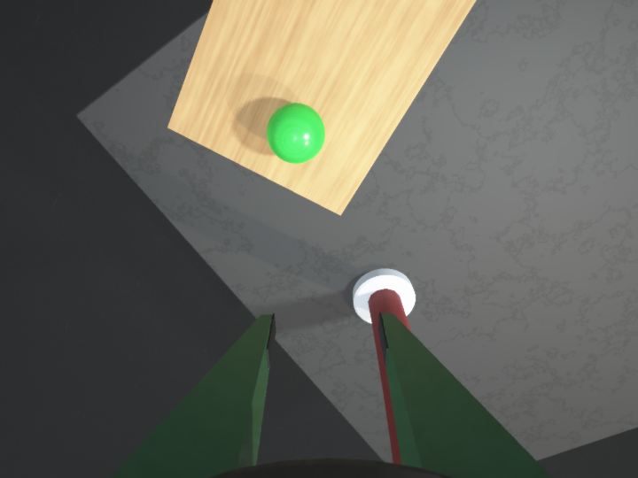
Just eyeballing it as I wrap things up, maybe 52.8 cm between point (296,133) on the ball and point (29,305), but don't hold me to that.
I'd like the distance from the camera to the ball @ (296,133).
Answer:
Around 40.2 cm.
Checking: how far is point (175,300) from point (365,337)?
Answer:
Roughly 103.5 cm in a straight line.
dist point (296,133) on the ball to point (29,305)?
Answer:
They're about 154.5 cm apart.
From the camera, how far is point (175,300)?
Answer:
Depth: 144.8 cm.
